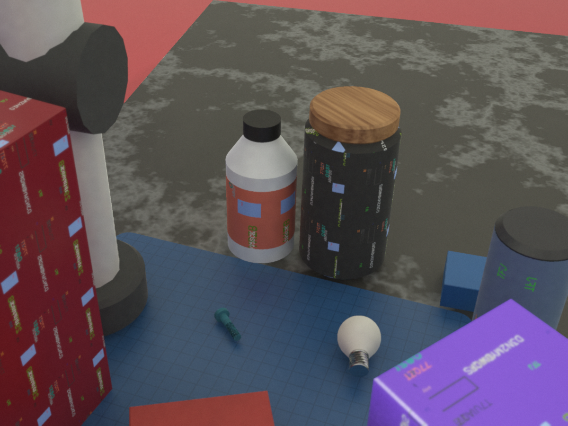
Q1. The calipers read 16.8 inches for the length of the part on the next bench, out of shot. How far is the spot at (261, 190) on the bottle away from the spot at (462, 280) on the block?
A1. 6.8 inches

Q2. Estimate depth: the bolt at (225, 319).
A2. 21.8 inches

